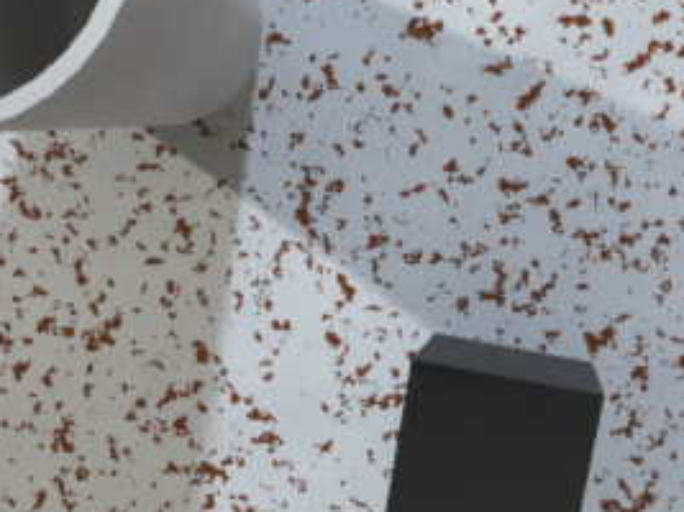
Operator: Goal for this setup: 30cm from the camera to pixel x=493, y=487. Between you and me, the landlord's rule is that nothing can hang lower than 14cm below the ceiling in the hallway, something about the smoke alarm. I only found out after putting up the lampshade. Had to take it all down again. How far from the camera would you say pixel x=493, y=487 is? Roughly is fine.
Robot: Approximately 21cm
